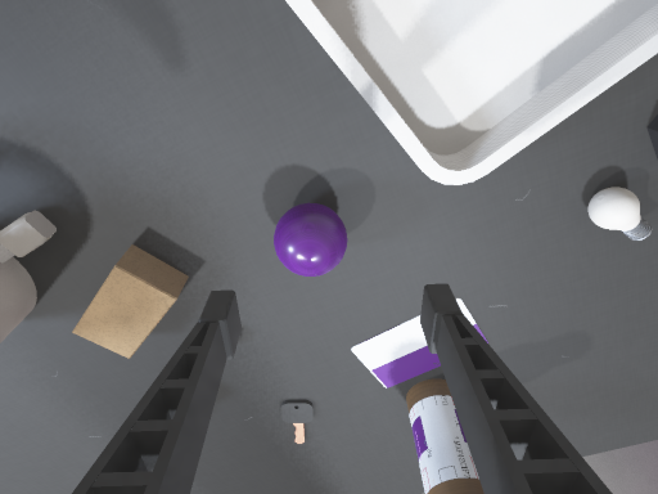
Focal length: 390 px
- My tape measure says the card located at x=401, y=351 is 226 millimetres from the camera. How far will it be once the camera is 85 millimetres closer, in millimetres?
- 141 millimetres
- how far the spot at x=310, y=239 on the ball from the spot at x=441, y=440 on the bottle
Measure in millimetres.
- roughly 138 millimetres
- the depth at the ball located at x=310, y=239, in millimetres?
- roughly 151 millimetres
